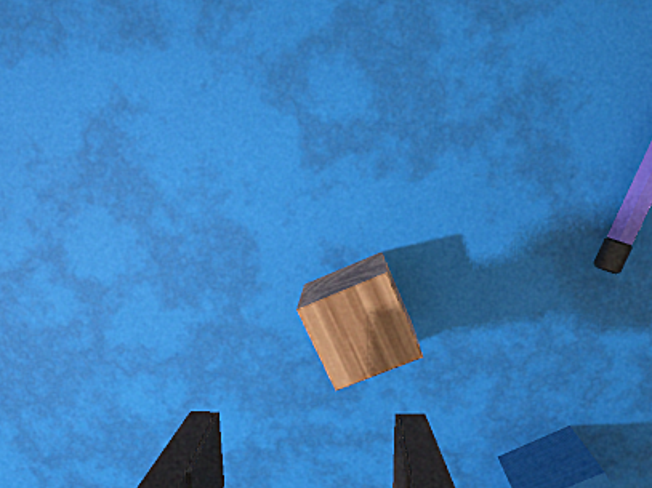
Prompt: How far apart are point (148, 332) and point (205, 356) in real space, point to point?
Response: The distance is about 25 mm.

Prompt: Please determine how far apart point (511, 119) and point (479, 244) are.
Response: I get 45 mm.

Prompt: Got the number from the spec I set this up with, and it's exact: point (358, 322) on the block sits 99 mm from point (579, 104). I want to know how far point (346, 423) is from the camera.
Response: Depth: 202 mm.

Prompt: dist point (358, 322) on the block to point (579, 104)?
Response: 99 mm, going by the figure you gave.

